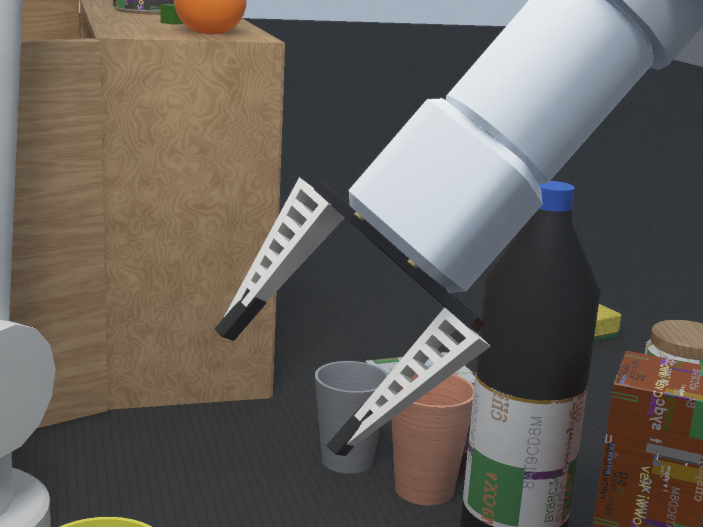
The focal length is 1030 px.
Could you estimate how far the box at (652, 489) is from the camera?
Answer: Looks like 74.4 centimetres.
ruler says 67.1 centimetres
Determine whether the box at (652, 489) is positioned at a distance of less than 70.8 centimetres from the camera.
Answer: Yep
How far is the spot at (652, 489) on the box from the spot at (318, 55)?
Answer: I get 305.2 centimetres.
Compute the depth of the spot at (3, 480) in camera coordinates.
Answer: 72.4 centimetres.
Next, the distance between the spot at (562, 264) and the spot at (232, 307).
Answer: It comes to 31.3 centimetres.
